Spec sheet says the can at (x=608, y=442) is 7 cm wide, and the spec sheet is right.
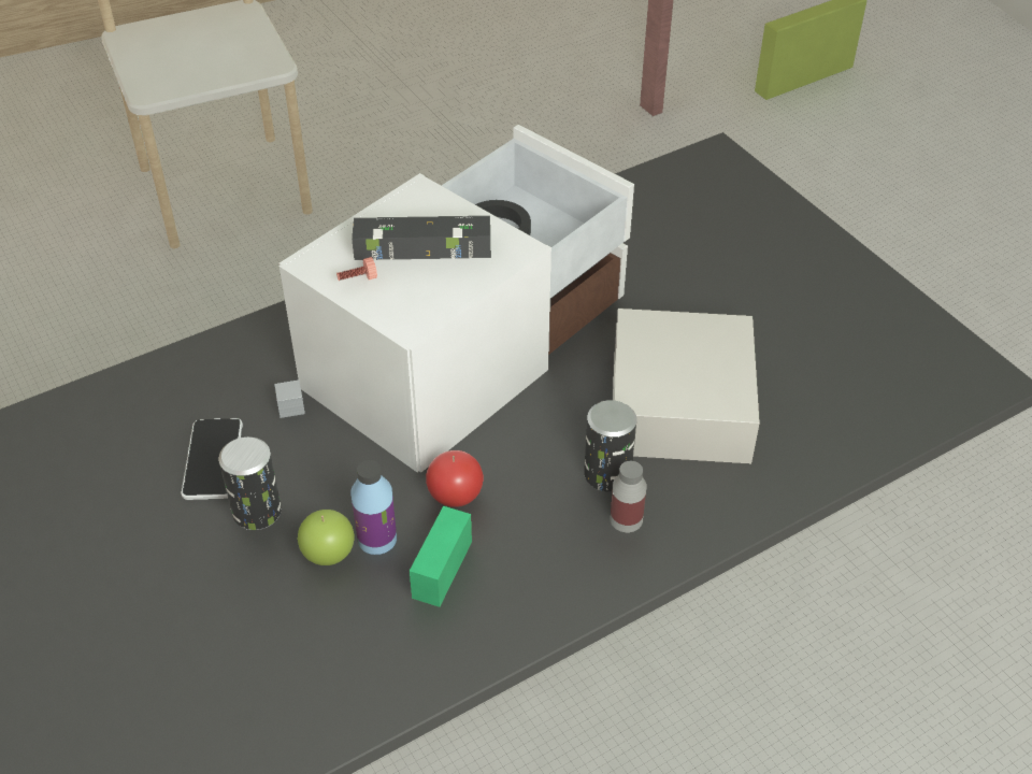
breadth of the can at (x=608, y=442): 7 cm.
